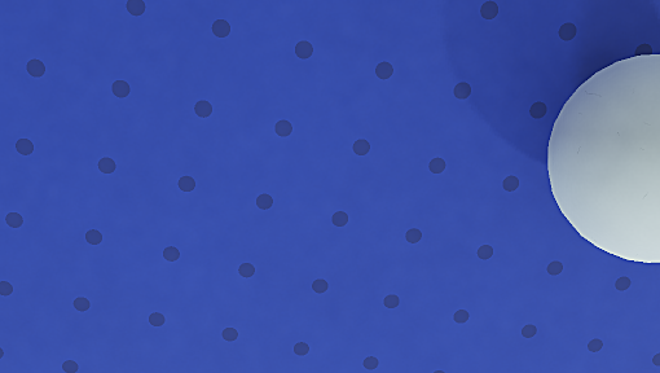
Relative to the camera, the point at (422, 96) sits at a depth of 7.1in.
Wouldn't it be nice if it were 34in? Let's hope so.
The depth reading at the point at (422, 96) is 7.1in.
